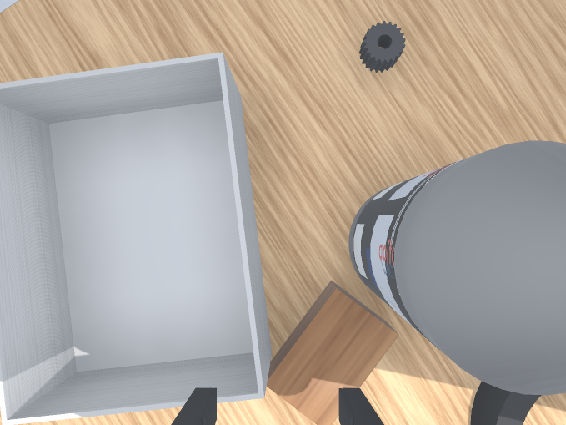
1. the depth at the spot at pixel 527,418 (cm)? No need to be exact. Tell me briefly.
21 cm, roughly.
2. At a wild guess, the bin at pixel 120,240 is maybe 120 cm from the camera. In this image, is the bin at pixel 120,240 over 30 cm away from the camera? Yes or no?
No.
